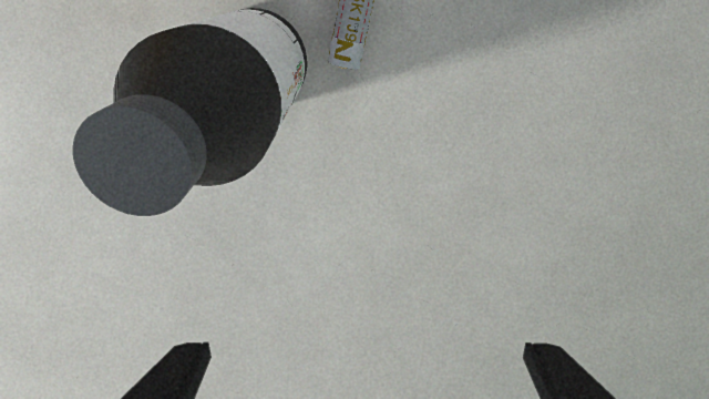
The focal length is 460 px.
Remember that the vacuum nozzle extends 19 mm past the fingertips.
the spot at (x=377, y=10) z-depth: 251 mm
